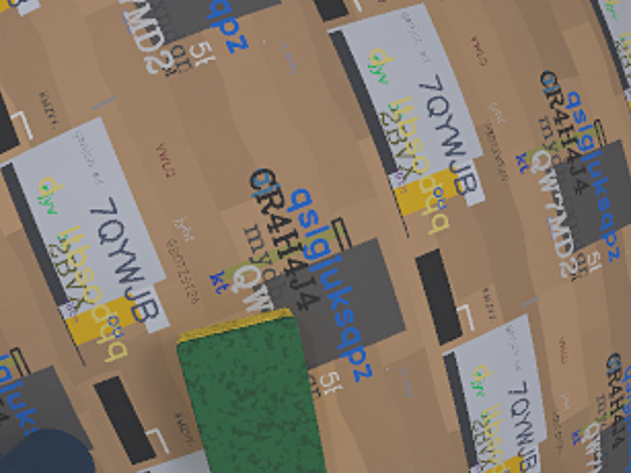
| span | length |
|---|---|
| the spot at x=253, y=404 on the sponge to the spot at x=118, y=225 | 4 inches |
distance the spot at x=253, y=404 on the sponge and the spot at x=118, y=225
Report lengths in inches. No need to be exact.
4 inches
